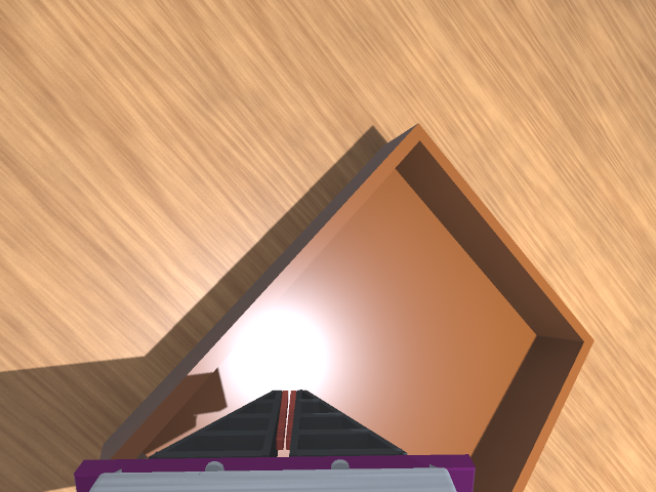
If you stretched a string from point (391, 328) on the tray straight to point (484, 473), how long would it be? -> approximately 11.2cm
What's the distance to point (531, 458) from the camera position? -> approximately 25.7cm
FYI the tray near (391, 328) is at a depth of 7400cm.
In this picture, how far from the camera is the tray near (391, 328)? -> Roughly 26.9cm. The 7400cm figure must have the wrong number or unit.
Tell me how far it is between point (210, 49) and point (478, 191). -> approximately 21.4cm
